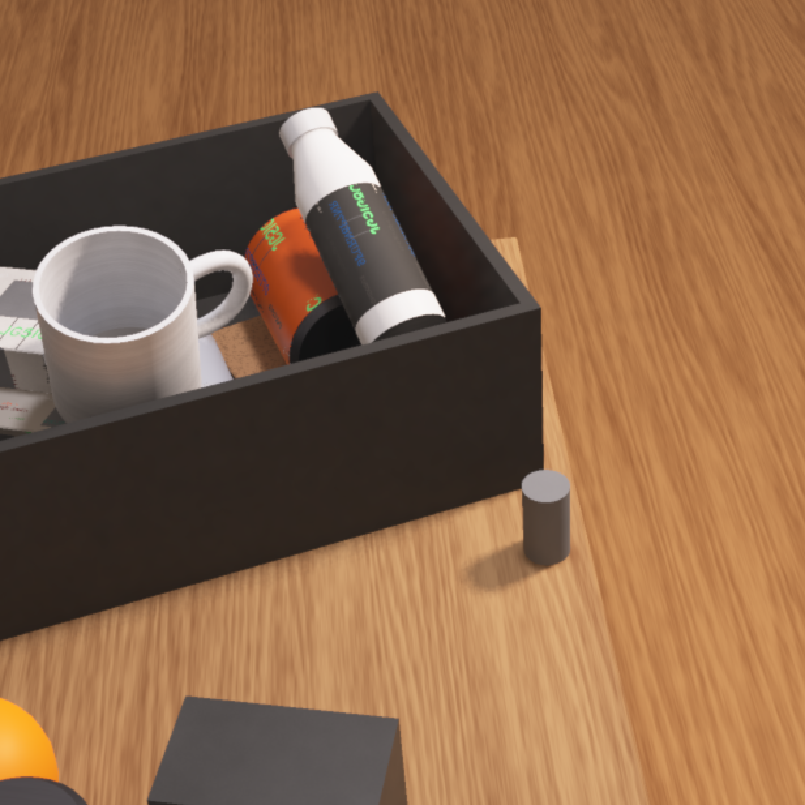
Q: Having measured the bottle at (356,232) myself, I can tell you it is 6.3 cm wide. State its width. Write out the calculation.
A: Real span ≈ 6.3 cm (as stated)
So the width is 6.3 cm.
